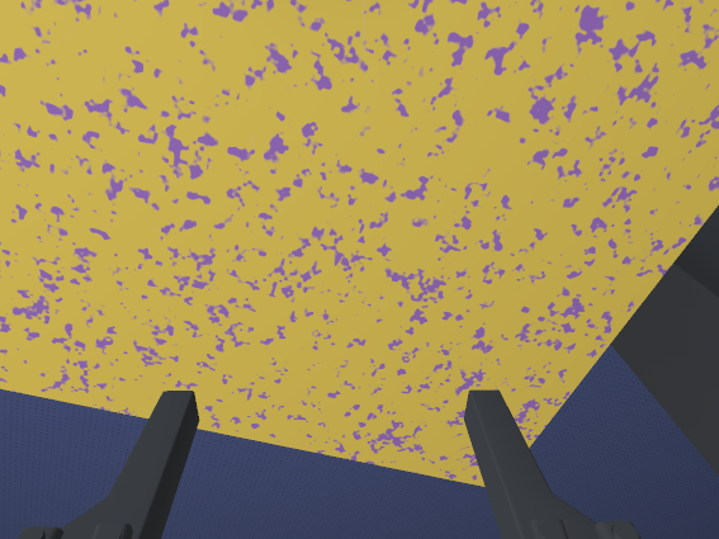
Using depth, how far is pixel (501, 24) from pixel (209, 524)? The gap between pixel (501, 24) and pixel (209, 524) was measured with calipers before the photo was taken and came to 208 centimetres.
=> 208 centimetres
